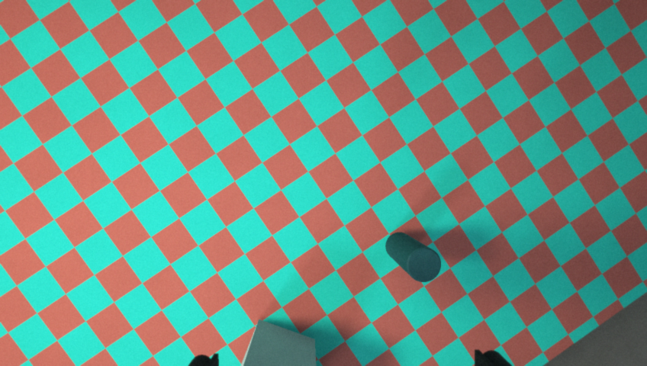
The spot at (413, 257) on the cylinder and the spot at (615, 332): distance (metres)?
Approximately 0.73 m
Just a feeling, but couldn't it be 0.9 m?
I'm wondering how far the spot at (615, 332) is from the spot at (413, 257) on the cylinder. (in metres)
Approximately 0.73 m
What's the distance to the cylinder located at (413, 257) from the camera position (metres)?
Approximately 0.22 m
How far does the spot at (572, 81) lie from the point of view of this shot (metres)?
Approximately 0.28 m
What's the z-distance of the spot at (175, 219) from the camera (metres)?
Approximately 0.27 m
